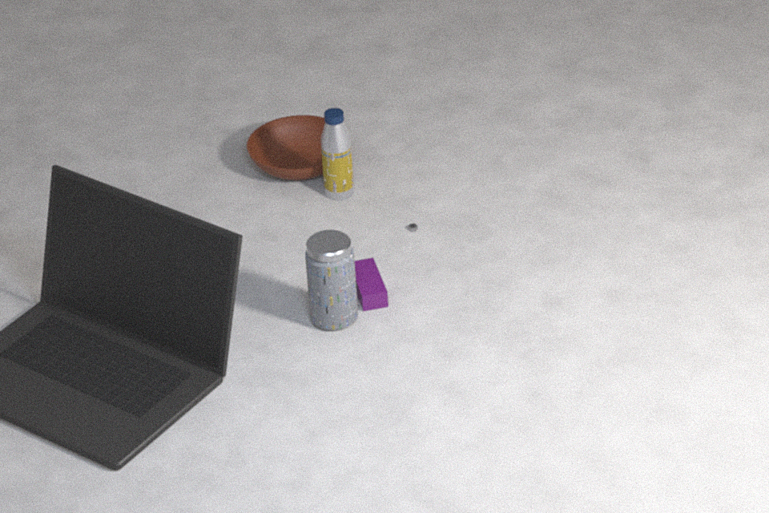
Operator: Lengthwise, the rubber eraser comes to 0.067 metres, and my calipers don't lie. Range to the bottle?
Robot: 3.52 metres.
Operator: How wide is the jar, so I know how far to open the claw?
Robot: 0.07 metres.
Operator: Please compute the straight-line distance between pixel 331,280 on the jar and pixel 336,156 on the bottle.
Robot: 0.34 metres.
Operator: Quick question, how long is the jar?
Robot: 0.14 metres.
